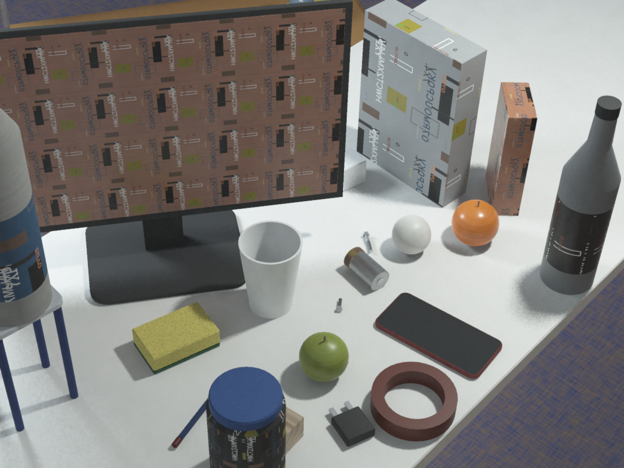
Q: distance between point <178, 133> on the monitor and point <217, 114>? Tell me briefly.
That's roughly 5.7 cm.
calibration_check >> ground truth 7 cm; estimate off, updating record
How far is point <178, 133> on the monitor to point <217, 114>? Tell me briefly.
The answer is 7 cm.
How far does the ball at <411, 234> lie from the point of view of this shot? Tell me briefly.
The camera is 189.7 cm from the ball at <411, 234>.
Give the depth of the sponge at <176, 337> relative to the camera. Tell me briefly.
173.9 cm from the camera.
